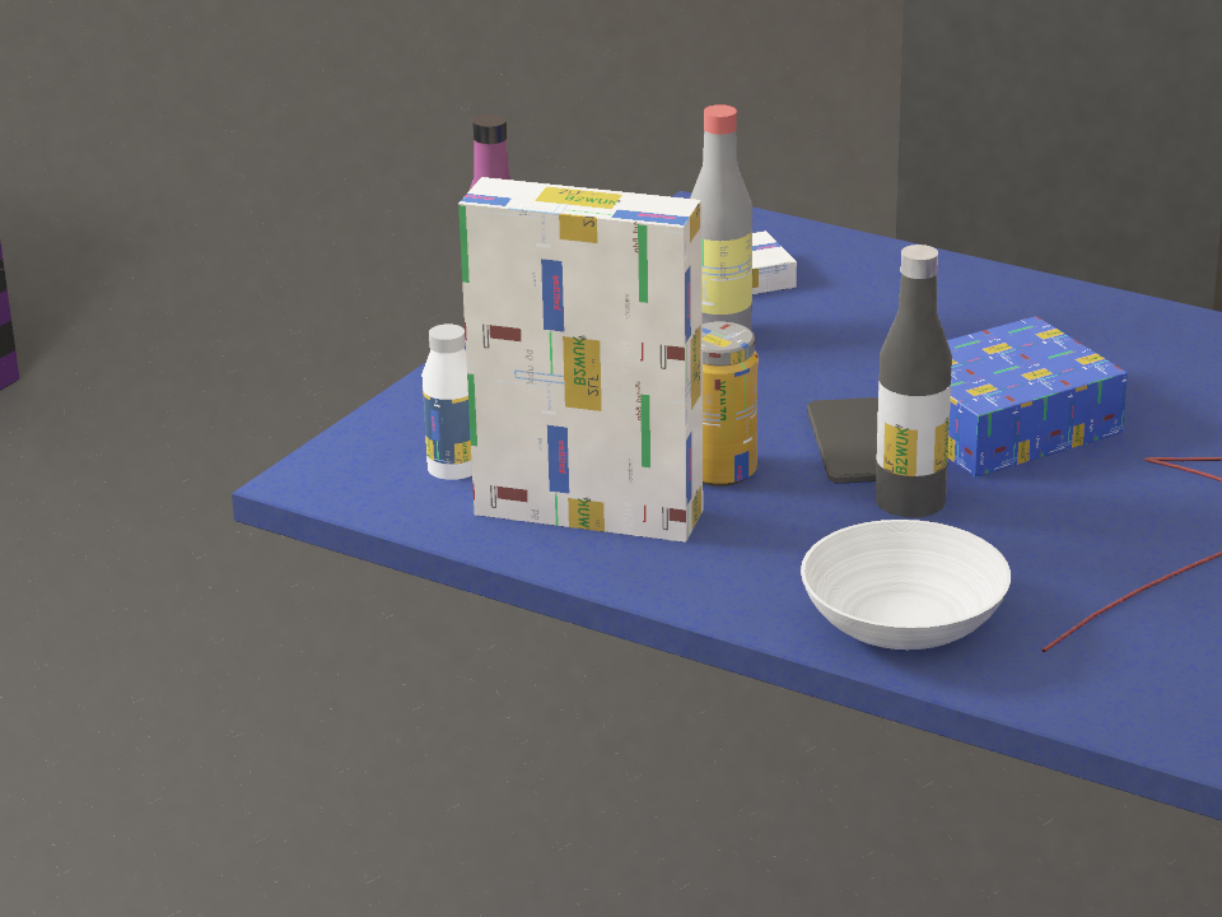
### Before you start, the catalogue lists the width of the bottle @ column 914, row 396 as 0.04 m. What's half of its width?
0.02 m

